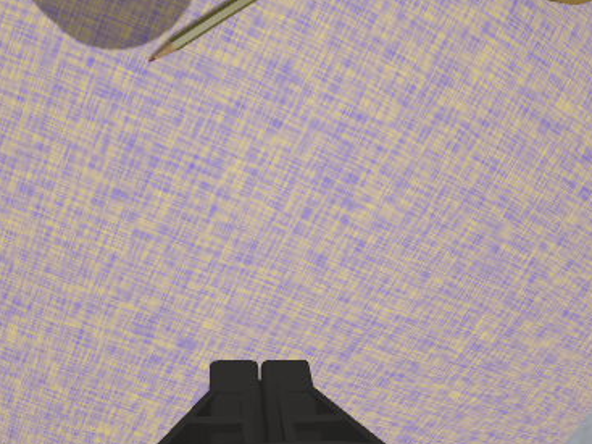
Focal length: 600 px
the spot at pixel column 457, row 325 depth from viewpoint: 19 inches
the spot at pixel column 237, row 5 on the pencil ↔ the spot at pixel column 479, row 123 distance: 7 inches
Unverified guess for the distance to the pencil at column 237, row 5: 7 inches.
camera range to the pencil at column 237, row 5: 13 inches
